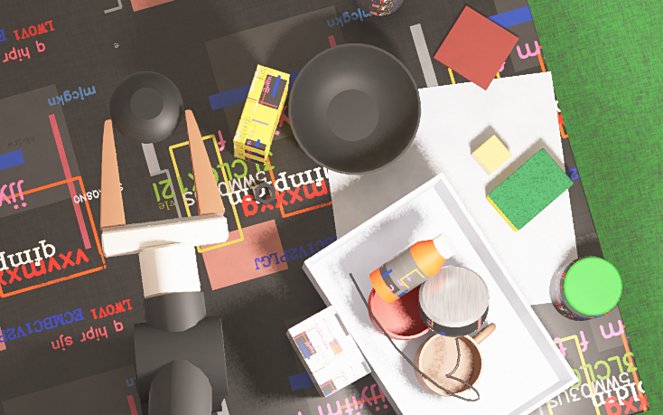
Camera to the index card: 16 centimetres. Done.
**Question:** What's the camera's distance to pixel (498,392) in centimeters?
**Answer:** about 274 centimetres

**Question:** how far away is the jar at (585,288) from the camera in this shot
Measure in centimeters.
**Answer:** about 264 centimetres

